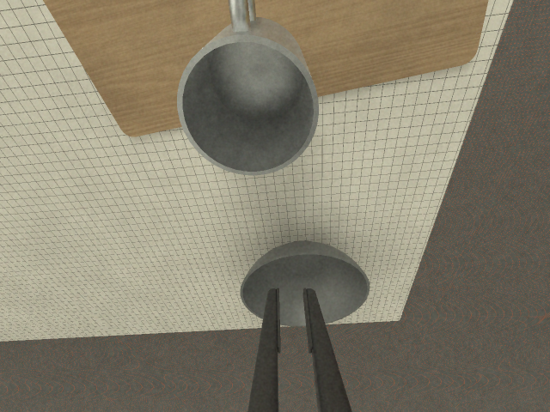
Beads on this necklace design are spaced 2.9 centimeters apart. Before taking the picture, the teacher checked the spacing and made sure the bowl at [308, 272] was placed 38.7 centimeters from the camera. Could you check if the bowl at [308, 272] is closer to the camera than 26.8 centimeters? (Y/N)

N

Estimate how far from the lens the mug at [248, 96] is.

approx. 23.2 centimeters

